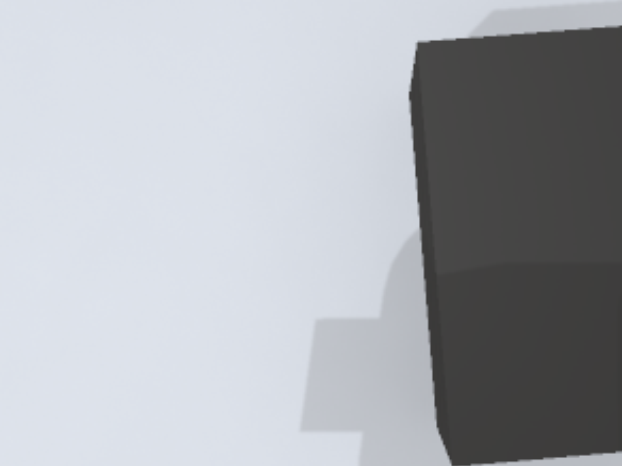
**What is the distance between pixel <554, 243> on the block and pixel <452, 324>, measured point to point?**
From pixel <554, 243> on the block to pixel <452, 324> it is 2 centimetres.

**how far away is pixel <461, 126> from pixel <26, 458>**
As the crow flies, pixel <26, 458> to pixel <461, 126> is 10.7 centimetres.

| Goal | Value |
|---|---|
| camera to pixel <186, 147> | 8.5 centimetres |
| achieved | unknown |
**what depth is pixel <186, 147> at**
Seen from the camera, pixel <186, 147> lies at a depth of 15.9 centimetres.

